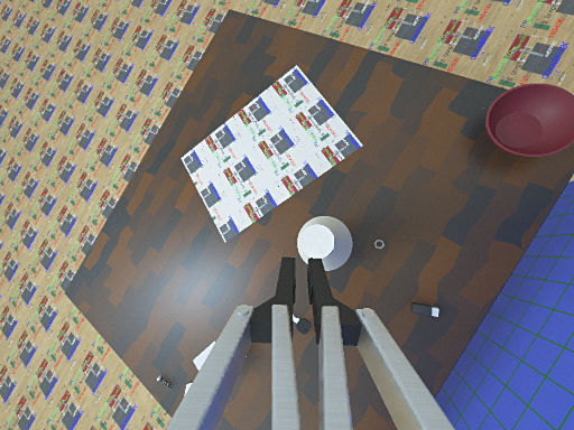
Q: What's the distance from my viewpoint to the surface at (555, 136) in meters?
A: 0.297m.
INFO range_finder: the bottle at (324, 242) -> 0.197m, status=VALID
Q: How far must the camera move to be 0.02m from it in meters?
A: 0.177m.
